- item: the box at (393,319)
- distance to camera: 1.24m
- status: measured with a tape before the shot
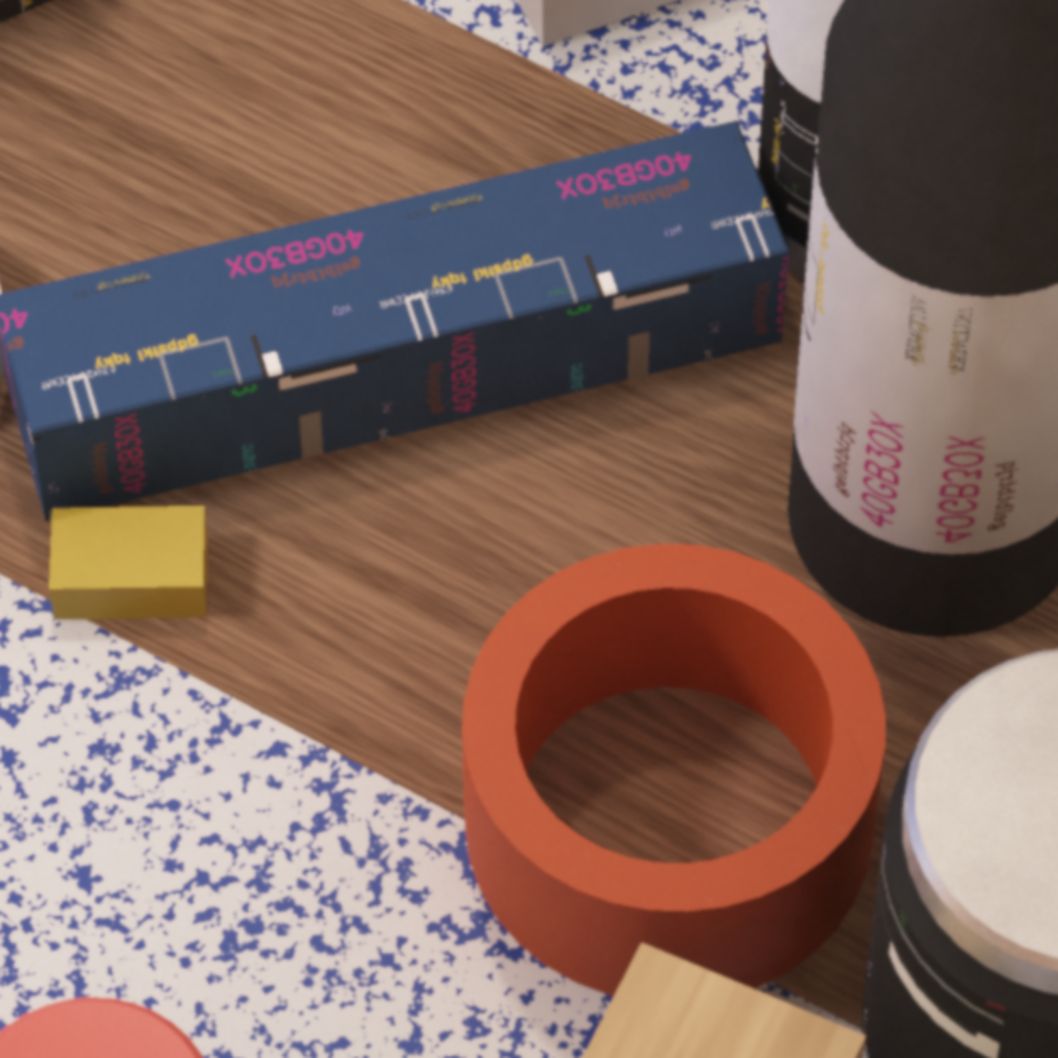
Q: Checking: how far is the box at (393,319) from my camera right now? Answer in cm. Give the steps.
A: Distance from the camera ≈ 124.0 cm, as given
So the depth is 124.0 cm.
